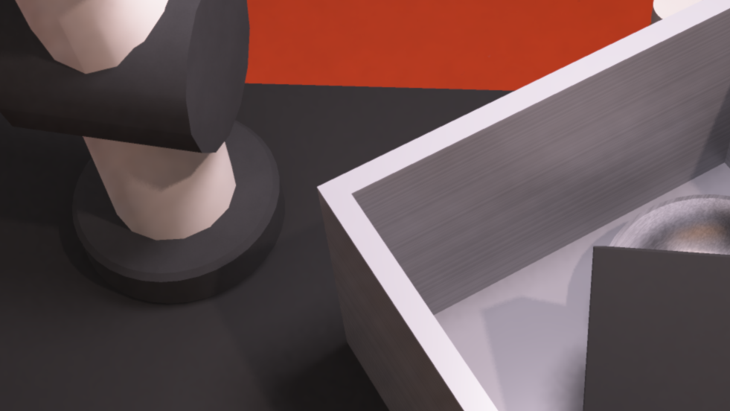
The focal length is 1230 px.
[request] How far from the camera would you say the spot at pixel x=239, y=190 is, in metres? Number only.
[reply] 0.816
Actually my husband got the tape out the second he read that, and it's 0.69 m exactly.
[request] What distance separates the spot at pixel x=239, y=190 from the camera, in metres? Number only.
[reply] 0.69
